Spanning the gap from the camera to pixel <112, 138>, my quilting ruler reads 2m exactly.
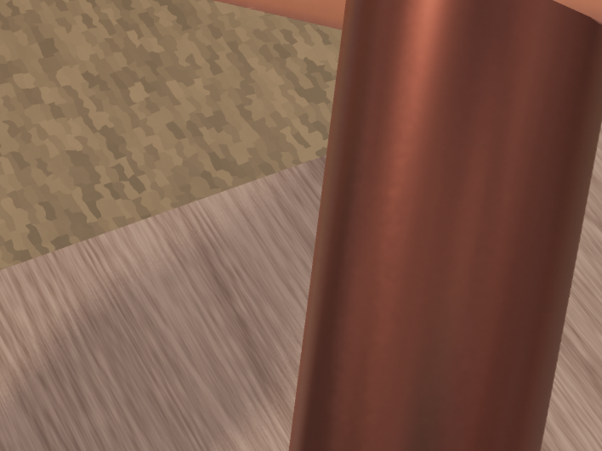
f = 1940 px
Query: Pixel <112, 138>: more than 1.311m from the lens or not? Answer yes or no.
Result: yes
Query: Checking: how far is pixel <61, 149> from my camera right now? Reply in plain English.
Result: The camera is separated from pixel <61, 149> by 1.992m.
